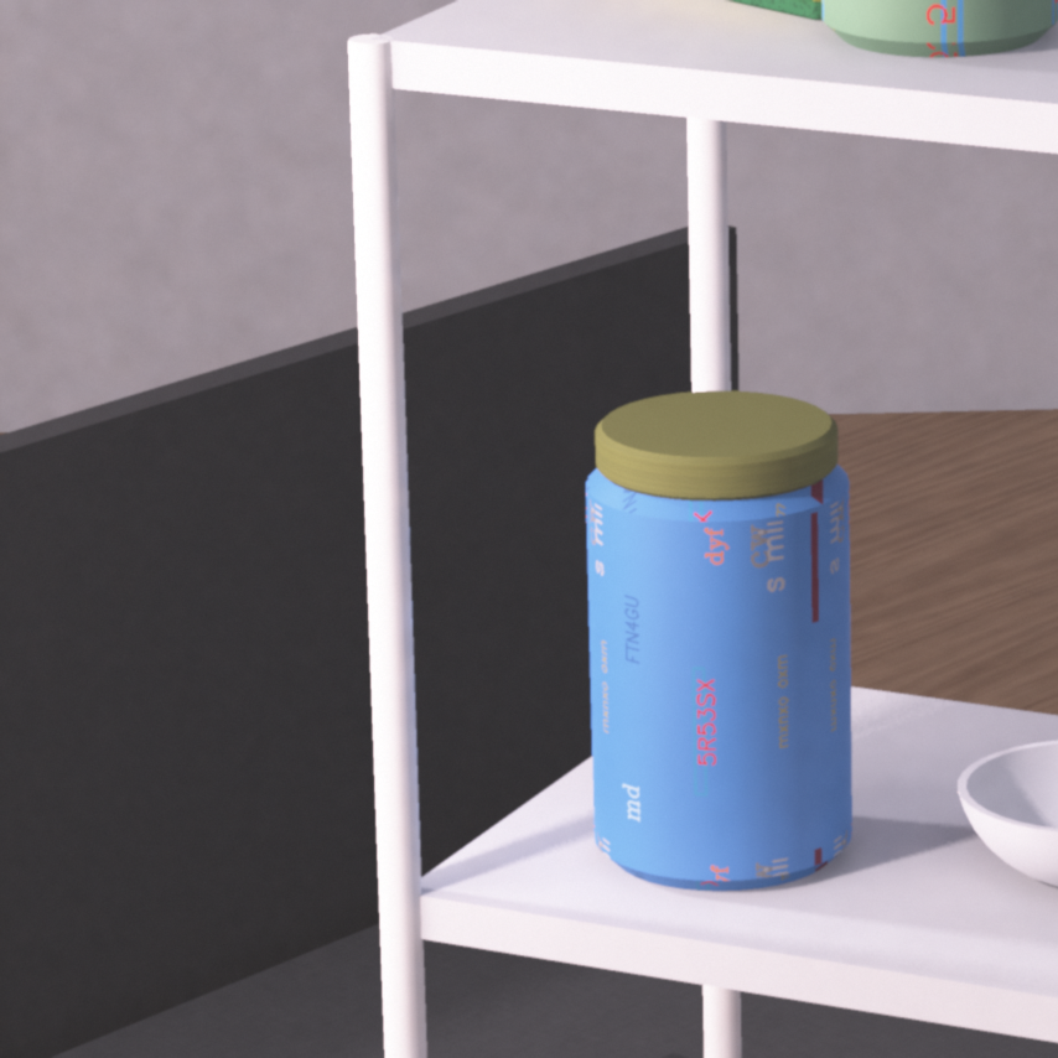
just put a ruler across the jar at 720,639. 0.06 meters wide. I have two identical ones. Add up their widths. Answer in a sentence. That would be 0.12 meters.
